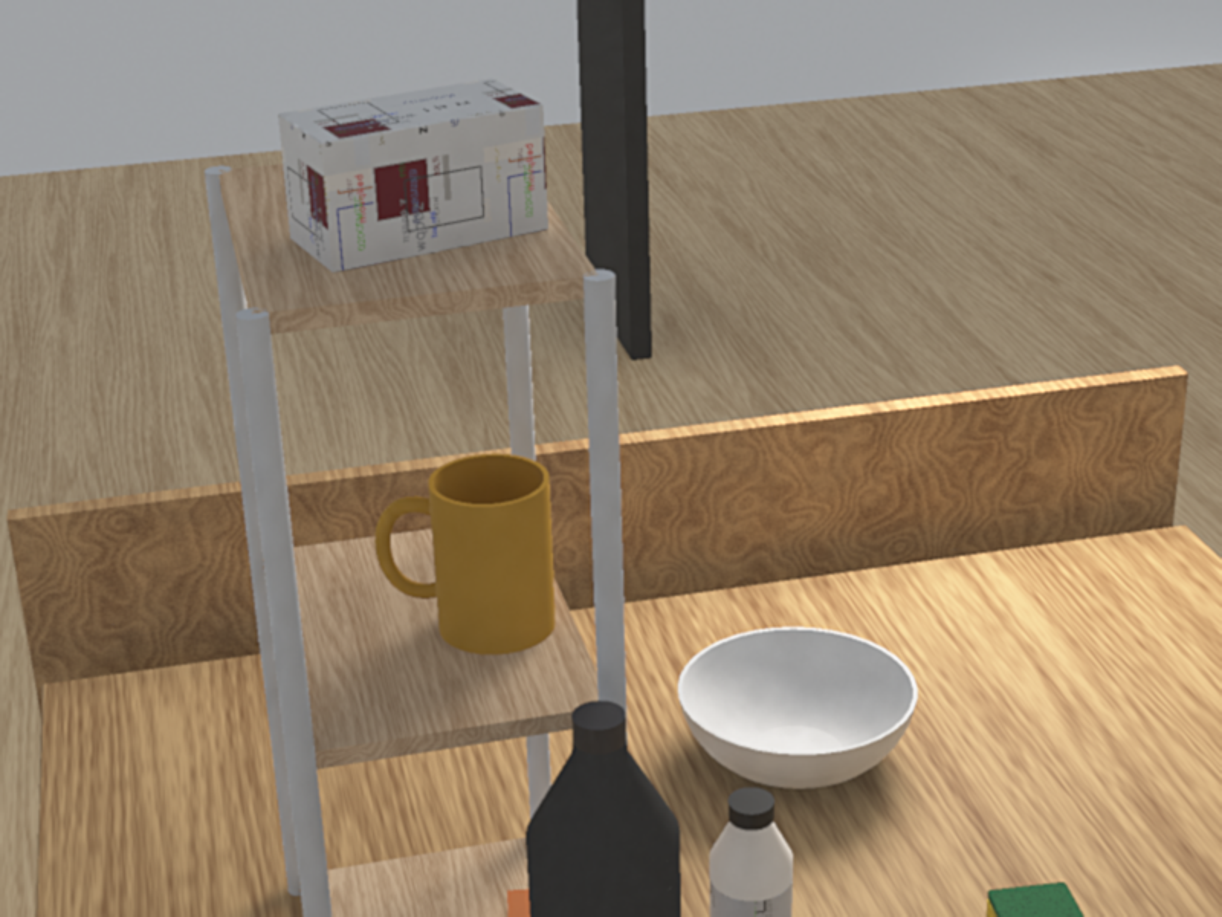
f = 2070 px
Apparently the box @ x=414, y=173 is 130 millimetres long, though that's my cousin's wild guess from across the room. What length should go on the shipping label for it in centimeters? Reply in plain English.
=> around 14.4 centimeters
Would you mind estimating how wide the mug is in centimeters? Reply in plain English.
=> Something like 11 centimeters.
